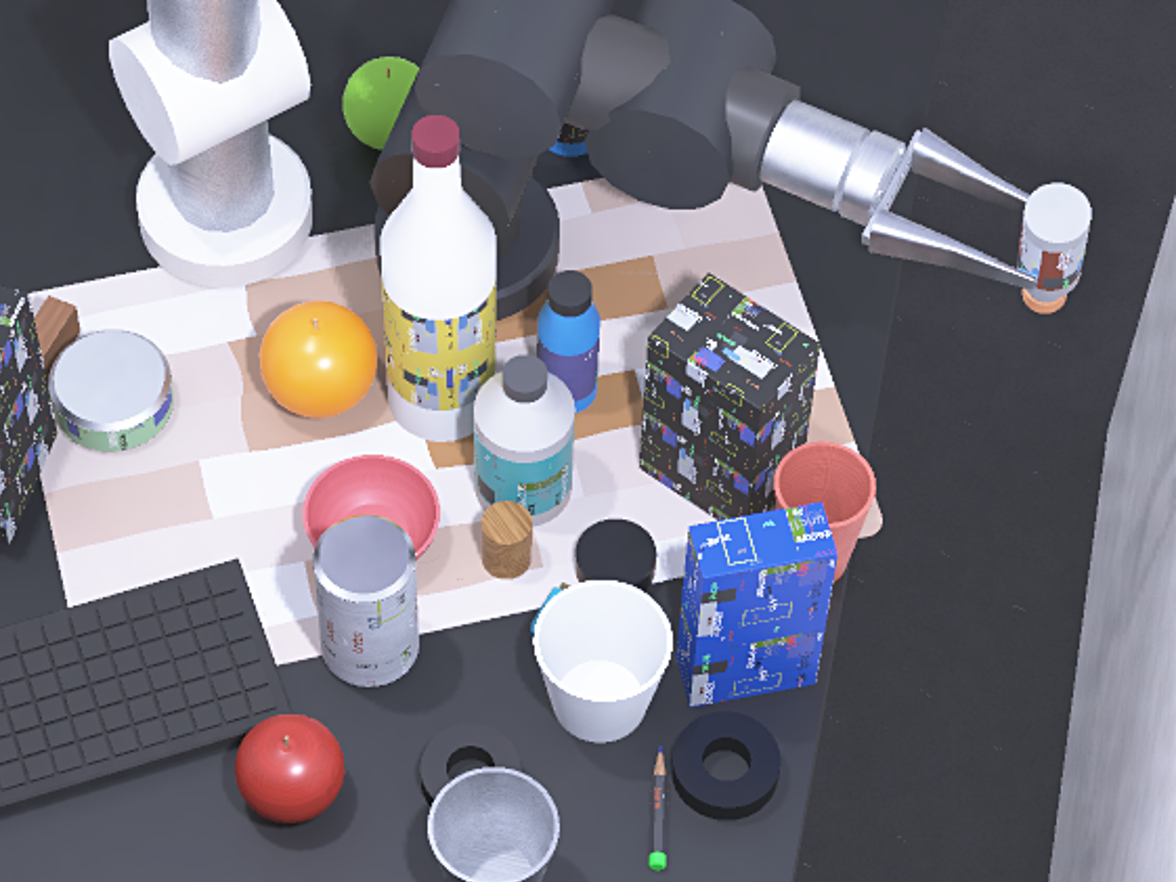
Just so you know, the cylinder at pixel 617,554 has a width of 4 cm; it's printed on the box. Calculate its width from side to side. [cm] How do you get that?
Physical span = 4.0 cm (your figure)
So the width is 4.0 cm.
